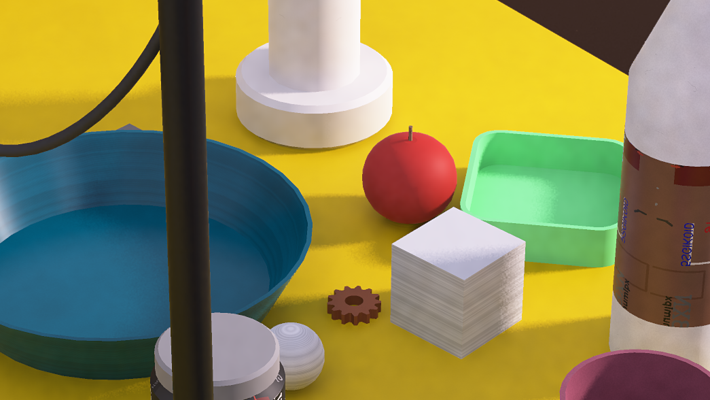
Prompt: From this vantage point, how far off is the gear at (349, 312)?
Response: 1.53 meters

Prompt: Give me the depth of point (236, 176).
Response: 1.62 meters

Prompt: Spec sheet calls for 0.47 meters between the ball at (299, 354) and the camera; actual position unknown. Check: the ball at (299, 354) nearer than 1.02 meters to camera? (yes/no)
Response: No

